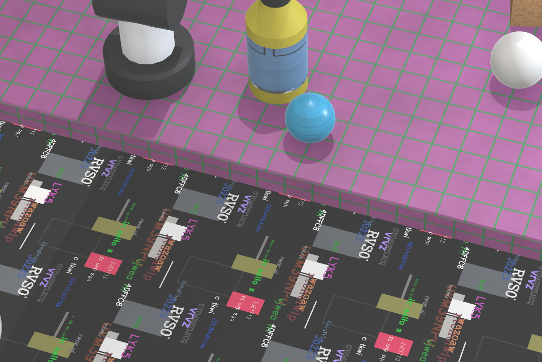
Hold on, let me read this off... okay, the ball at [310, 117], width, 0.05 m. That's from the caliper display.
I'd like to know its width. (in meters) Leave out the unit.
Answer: 0.05
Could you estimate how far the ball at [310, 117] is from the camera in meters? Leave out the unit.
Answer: 1.7
